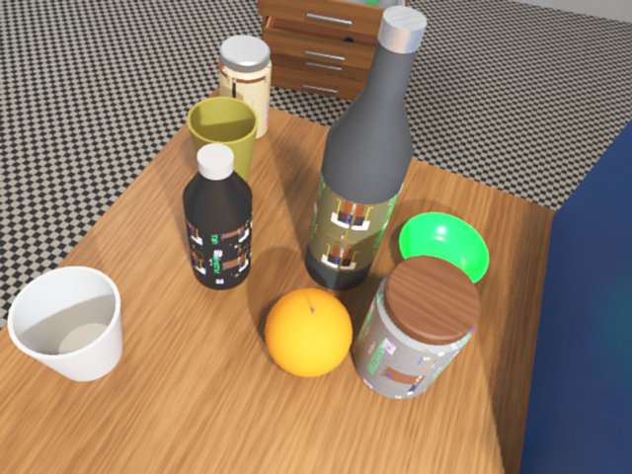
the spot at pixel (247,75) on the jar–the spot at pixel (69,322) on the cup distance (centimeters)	33.4
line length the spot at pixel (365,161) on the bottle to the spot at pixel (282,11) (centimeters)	138.6
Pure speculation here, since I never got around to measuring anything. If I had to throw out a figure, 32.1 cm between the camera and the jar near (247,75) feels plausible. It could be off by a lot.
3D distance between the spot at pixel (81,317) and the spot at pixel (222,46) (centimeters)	34.2
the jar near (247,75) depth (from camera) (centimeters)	59.2
